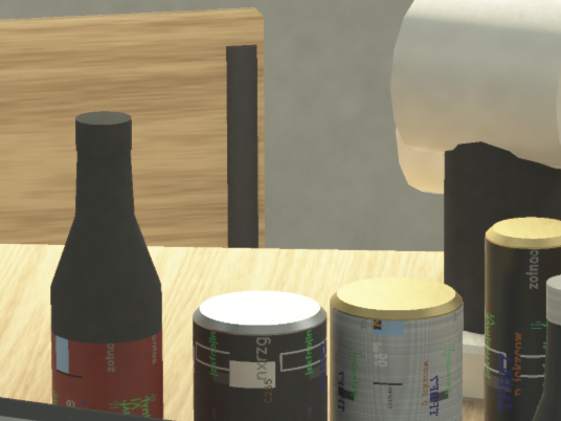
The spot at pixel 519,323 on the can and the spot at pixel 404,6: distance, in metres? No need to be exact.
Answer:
3.1 metres
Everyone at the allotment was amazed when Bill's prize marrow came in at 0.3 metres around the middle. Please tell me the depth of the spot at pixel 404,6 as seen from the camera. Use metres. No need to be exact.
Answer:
5.7 metres
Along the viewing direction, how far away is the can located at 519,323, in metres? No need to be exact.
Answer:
2.6 metres
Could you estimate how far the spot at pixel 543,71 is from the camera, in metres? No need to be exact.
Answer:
2.7 metres
